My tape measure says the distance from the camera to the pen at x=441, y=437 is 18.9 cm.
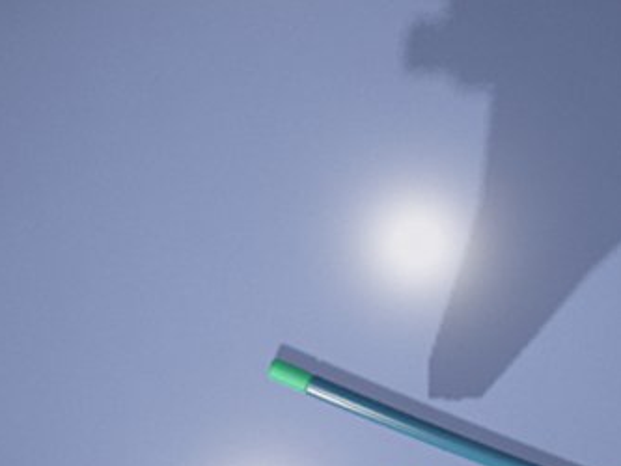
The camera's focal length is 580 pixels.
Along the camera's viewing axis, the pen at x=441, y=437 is 18.9 cm out.
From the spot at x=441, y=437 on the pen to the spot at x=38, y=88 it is 20.7 cm.
